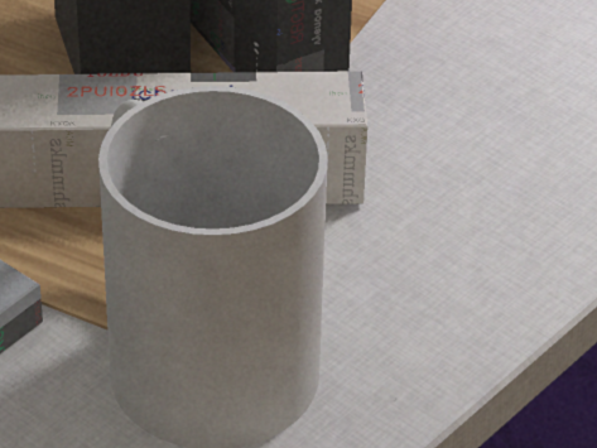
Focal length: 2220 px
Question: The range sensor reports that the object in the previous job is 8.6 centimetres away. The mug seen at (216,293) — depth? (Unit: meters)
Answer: 0.796 meters.

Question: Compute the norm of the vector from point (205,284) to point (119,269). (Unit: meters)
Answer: 0.038 meters.

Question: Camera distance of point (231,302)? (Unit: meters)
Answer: 0.8 meters.

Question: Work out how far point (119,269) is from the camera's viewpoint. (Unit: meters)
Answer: 0.812 meters.

